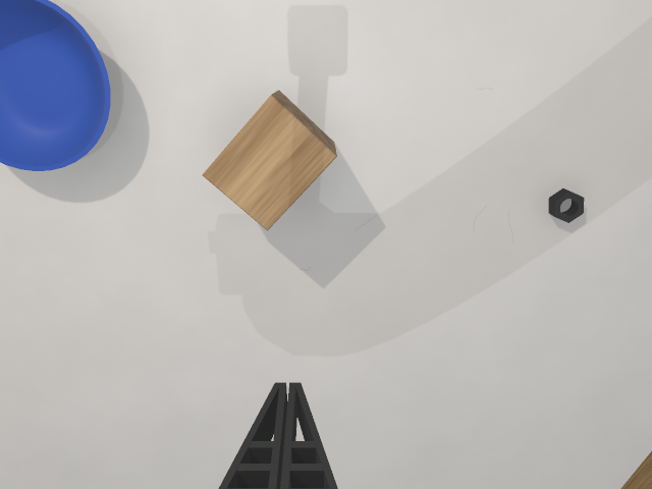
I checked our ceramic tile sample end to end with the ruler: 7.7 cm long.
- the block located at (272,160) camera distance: 28 cm
